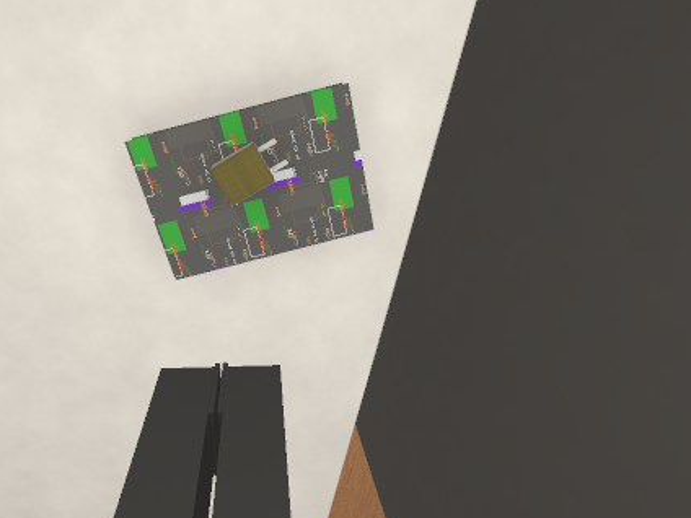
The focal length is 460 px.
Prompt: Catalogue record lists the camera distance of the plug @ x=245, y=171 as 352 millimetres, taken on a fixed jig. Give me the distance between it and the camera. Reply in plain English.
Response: It's 352 millimetres.

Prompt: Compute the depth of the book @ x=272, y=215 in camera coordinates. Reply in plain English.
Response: Depth: 396 millimetres.

